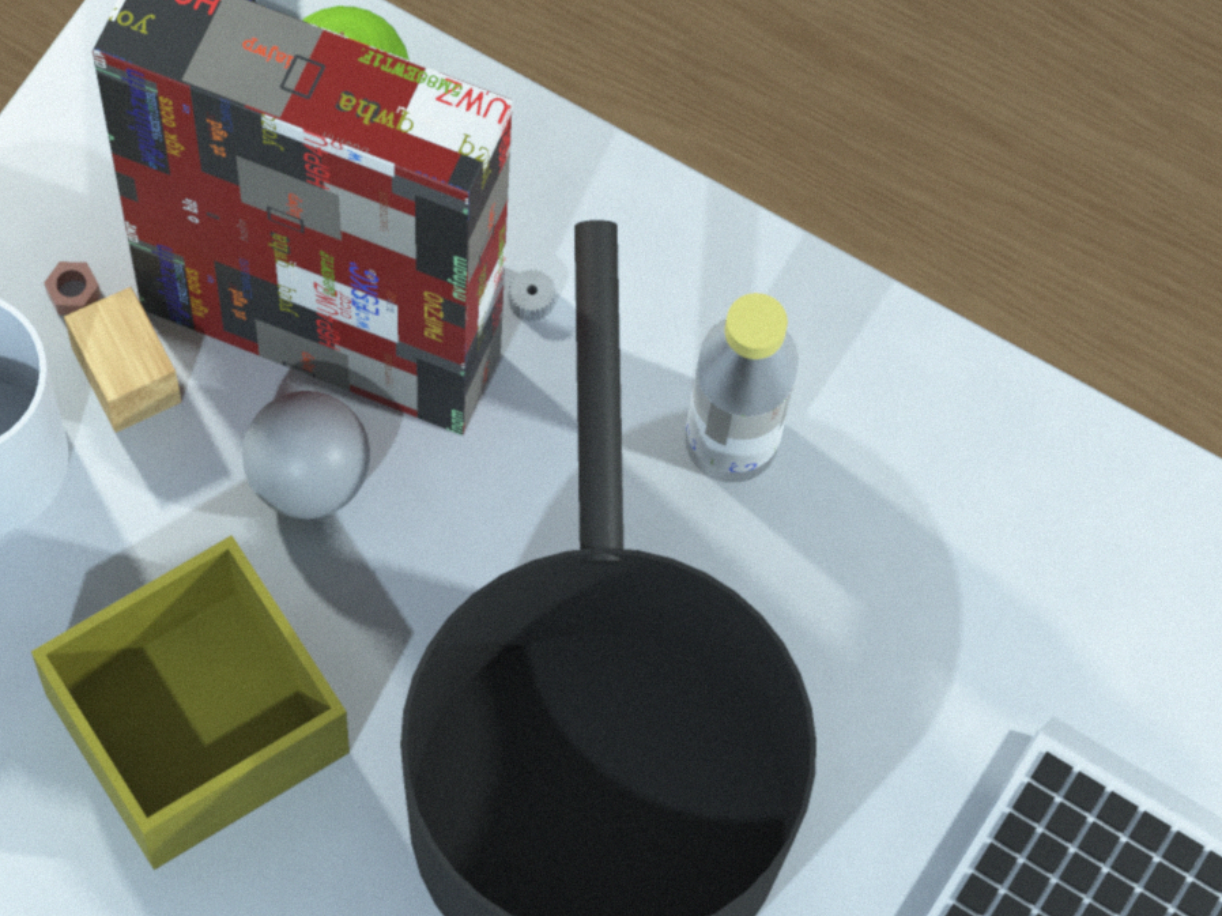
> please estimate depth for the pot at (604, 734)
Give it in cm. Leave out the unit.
177
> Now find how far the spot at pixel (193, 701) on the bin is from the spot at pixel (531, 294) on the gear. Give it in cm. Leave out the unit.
29
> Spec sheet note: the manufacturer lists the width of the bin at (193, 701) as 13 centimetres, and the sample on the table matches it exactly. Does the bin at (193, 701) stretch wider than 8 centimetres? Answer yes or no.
yes
